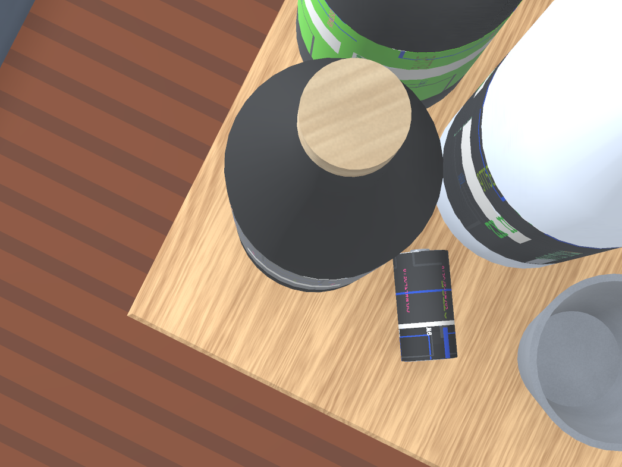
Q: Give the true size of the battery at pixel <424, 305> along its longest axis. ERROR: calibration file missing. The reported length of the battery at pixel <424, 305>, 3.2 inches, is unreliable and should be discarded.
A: The longest visible dimension of the battery at pixel <424, 305> is 2 inches.
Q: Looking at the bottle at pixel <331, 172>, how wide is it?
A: The span of the bottle at pixel <331, 172> from edge to edge is 3 inches.
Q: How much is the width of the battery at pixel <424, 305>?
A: The width across the battery at pixel <424, 305> works out to 1 inch.
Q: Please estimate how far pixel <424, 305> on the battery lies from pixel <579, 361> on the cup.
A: A straight line from pixel <424, 305> on the battery to pixel <579, 361> on the cup would be 3.2 inches long.
